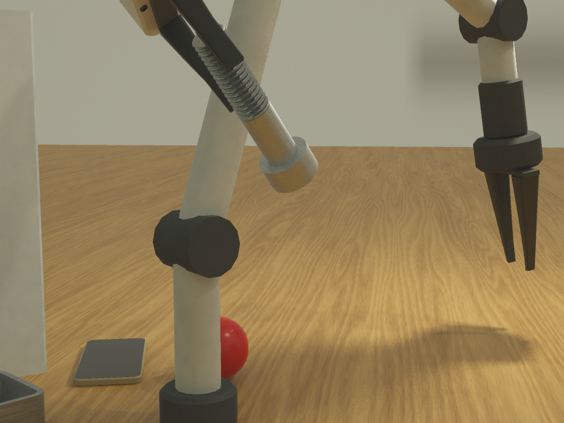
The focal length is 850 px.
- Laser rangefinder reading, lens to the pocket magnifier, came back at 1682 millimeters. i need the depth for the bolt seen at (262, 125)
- ~473 millimeters
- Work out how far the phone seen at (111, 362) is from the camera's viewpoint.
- ~907 millimeters
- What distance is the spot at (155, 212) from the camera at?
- ~2165 millimeters
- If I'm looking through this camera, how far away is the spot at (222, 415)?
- ~729 millimeters
